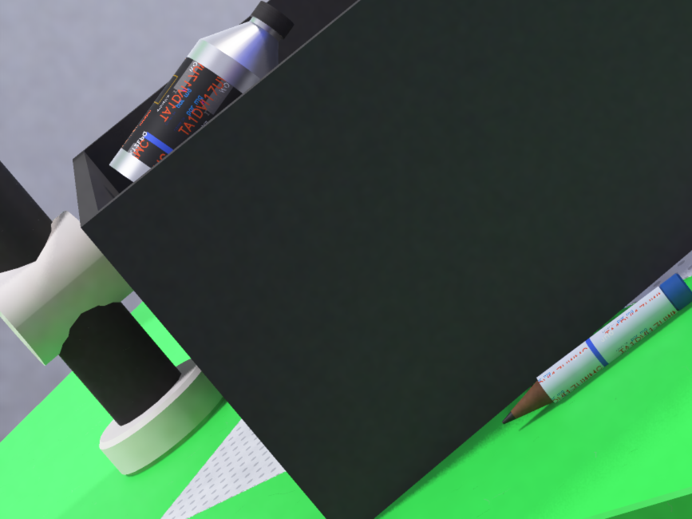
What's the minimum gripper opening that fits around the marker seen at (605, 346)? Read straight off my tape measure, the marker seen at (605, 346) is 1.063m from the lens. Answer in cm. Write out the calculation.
Distance from the camera ≈ 106.3 cm, as given
Edges: (585, 341), (604, 366)
Span in the image = √((604 - 585)² + (366 - 341)²) = 31 px
Focal length ≈ 1890 px
Actual span = distance from the camera × span in the image / focal length = 106.3 × 31 / 1890 = 1.7 cm
